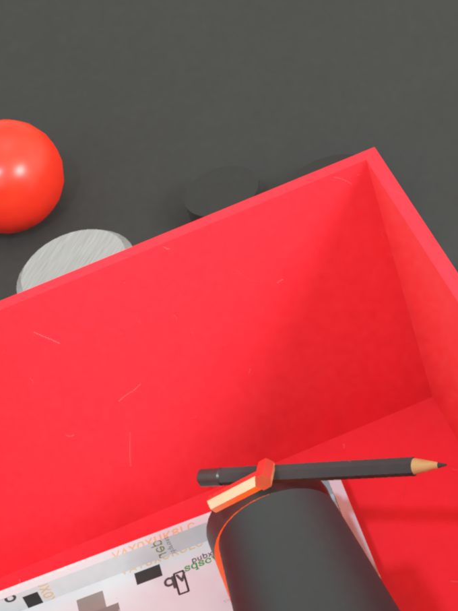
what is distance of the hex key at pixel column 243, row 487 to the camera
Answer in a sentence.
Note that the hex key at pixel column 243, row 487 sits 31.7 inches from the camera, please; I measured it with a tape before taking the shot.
The camera is 31.7 inches from the hex key at pixel column 243, row 487.
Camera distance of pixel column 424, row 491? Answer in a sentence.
The camera is 34.9 inches from pixel column 424, row 491.
